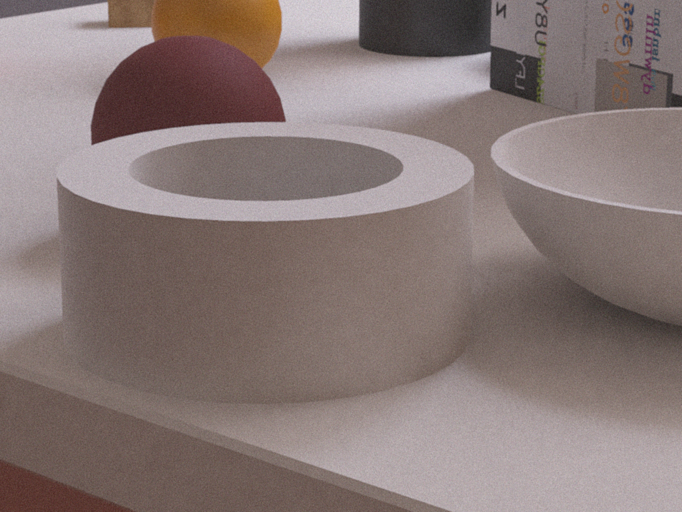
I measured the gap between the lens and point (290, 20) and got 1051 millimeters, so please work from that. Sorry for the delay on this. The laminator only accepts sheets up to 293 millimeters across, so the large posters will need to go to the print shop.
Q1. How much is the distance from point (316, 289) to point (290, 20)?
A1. roughly 612 millimeters

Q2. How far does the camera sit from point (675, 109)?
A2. roughly 601 millimeters

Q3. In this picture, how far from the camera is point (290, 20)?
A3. 1051 millimeters

